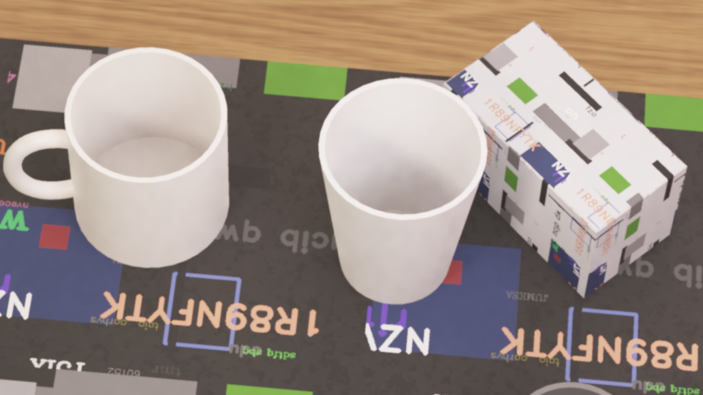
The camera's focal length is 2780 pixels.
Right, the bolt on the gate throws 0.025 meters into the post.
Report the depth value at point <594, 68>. 2.72 meters or so.
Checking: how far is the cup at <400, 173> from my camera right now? Roughly 1.56 meters from the viewpoint.
